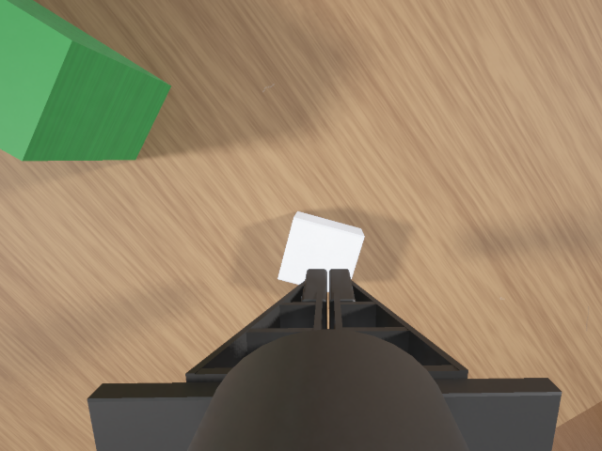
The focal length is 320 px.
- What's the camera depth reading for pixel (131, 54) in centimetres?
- 21.1 cm
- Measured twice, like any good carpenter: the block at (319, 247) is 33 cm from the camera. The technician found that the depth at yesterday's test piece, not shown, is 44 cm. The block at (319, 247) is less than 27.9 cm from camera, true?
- No
